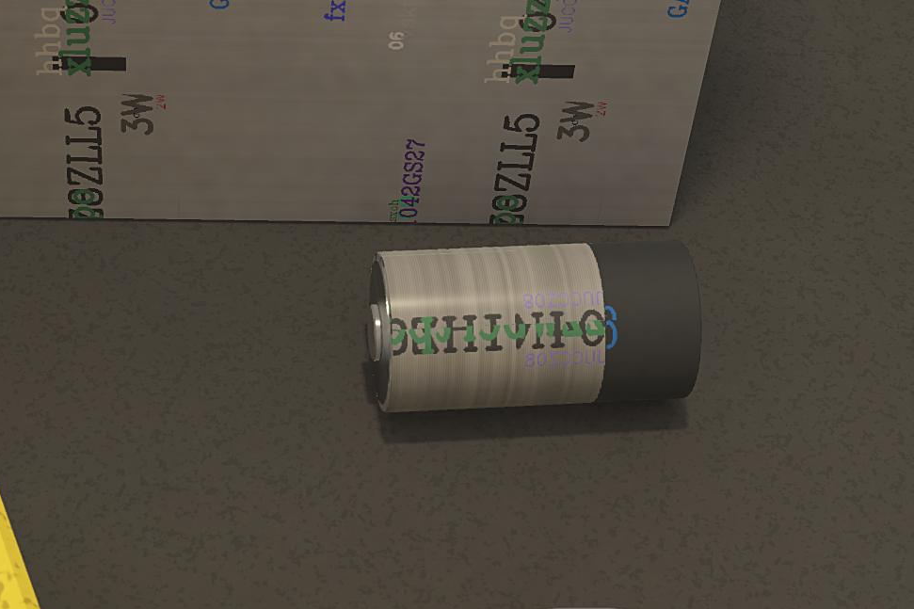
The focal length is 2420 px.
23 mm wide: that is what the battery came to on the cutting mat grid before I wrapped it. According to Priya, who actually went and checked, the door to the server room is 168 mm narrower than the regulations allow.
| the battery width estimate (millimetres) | 23 |
